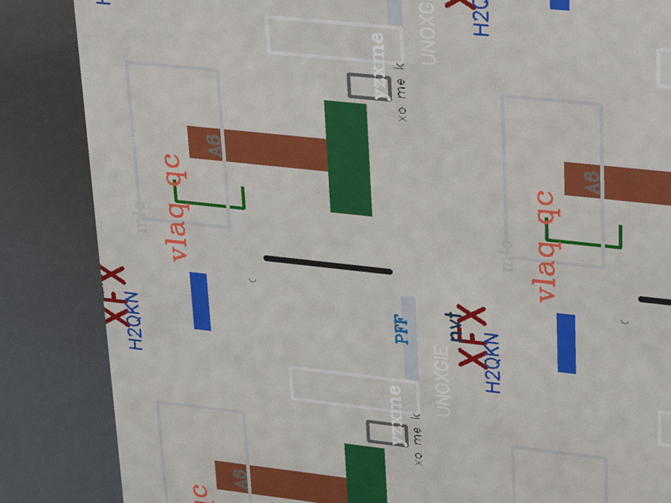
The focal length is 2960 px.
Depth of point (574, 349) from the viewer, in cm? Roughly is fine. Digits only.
80
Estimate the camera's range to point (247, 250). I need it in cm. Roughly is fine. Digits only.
82
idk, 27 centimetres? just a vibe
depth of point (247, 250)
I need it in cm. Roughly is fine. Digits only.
82
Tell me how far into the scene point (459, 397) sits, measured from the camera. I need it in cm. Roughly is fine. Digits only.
82
